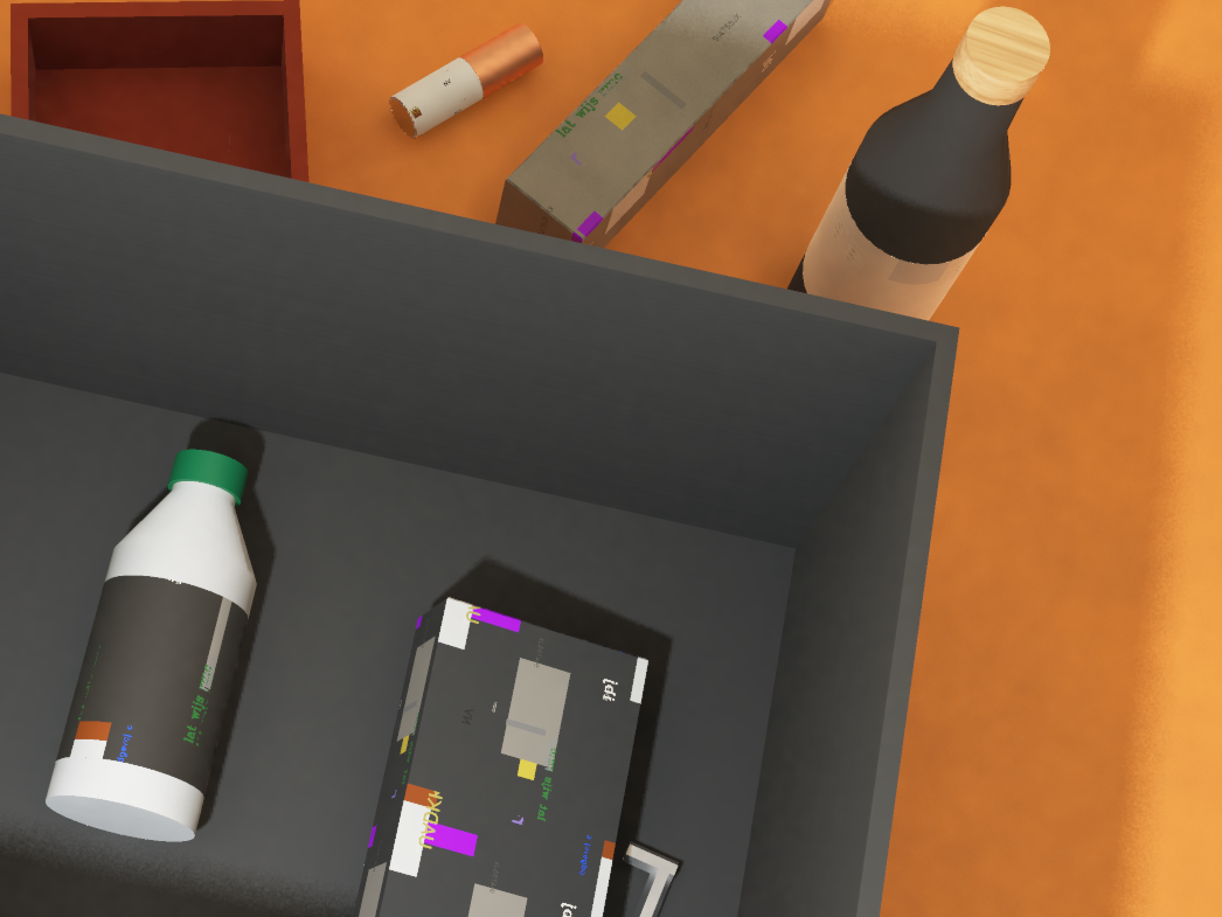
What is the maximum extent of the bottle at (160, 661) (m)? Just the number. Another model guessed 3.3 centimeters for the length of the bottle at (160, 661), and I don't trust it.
0.153

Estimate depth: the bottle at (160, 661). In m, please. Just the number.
0.903

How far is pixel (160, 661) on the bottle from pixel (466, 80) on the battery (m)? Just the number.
0.308

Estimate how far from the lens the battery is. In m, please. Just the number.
1.051

